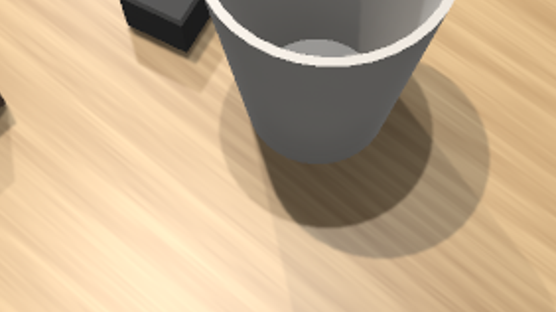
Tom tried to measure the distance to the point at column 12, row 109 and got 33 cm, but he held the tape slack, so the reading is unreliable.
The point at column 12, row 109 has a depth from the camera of 34.8 cm.
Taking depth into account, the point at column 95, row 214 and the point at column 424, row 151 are 13.1 cm apart.
